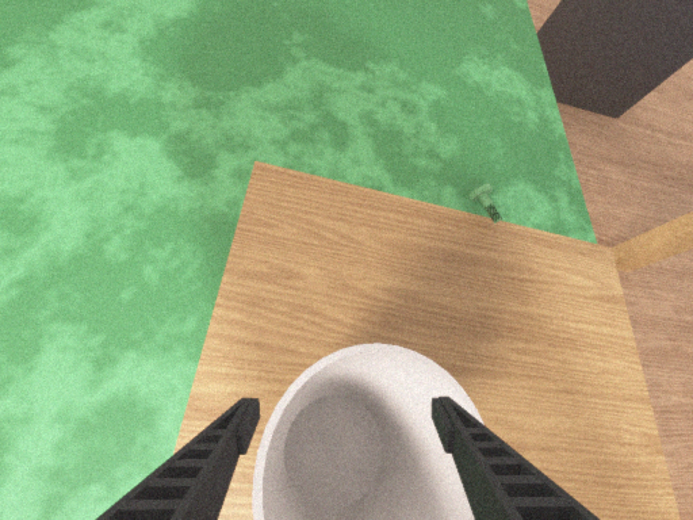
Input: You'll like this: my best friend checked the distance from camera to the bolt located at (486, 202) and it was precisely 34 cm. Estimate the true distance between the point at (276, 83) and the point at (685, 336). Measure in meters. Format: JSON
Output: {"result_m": 1.899}
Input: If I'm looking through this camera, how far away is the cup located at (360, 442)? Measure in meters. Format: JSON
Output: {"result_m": 0.235}
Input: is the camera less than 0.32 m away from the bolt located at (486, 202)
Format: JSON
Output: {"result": false}
